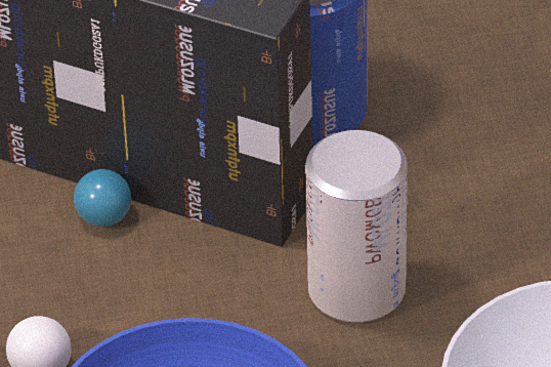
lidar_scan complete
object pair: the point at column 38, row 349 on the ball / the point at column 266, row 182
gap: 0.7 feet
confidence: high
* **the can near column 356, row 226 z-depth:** 6.6 feet.
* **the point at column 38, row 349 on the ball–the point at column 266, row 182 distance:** 0.7 feet.
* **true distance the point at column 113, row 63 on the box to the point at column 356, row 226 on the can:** 0.7 feet.
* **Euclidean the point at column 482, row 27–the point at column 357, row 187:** 1.2 feet.
